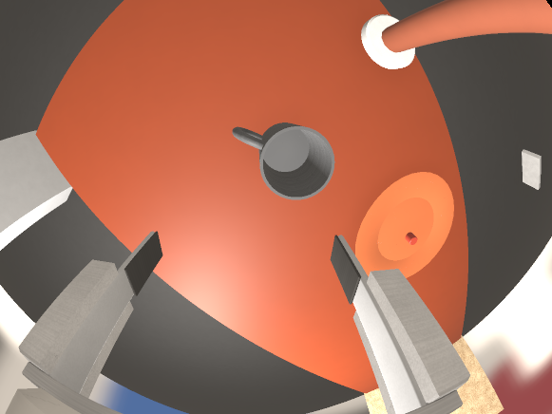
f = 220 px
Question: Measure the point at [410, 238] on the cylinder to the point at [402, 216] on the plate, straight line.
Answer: approx 5 centimeters

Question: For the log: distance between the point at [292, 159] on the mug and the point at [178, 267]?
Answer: Around 28.3 centimeters.

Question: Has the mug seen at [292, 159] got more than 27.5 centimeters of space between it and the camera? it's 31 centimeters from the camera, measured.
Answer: Yes

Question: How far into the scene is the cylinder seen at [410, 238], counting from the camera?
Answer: 36.8 centimeters from the camera.

